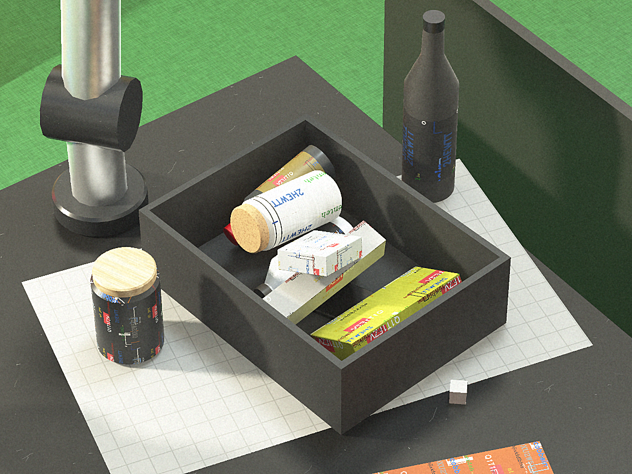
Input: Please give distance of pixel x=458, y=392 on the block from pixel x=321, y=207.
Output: around 1ft
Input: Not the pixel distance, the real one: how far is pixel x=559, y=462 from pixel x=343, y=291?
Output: around 1.3ft
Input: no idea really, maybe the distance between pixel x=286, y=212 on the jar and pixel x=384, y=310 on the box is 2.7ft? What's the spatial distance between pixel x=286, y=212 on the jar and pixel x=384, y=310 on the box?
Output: around 0.6ft
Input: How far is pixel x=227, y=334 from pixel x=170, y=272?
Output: around 0.4ft
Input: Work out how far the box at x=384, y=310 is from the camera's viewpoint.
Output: around 9.5ft
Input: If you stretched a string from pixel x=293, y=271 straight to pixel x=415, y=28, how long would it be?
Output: around 2.3ft
